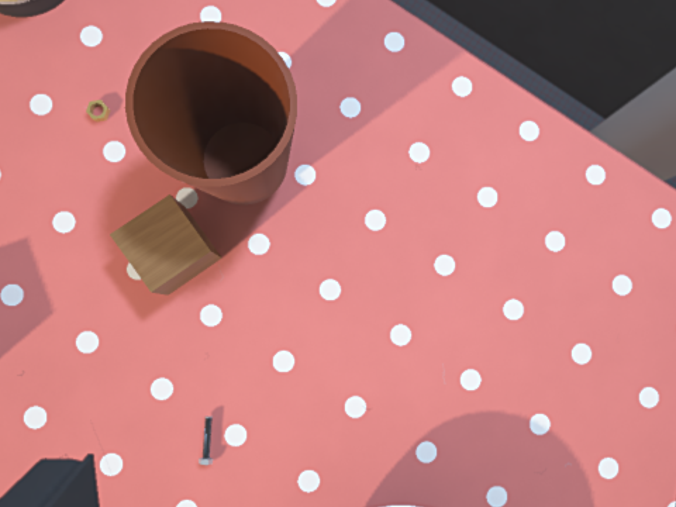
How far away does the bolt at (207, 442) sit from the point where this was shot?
Relative to the camera, the bolt at (207, 442) sits at a depth of 34.5 centimeters.
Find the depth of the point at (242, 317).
The point at (242, 317) has a depth from the camera of 35.6 centimeters.
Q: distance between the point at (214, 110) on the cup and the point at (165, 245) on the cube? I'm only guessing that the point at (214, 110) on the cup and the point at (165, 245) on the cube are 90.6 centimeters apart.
The distance from the point at (214, 110) on the cup to the point at (165, 245) on the cube is 7.2 centimeters.
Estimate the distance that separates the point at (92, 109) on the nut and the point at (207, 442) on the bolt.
The 3D distance between the point at (92, 109) on the nut and the point at (207, 442) on the bolt comes to 18.4 centimeters.
